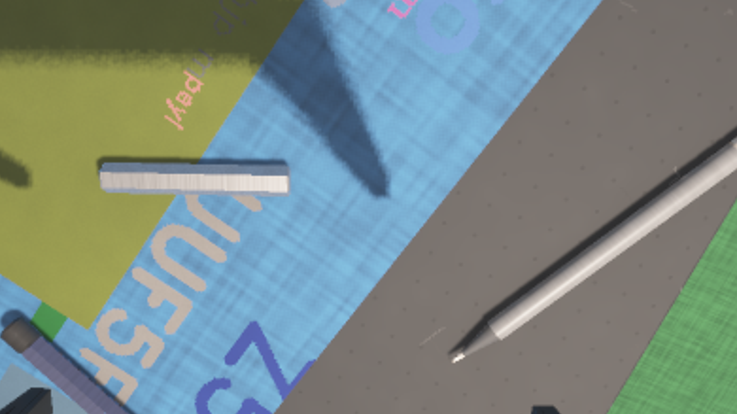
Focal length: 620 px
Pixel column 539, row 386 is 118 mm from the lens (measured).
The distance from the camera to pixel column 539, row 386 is 118 mm.
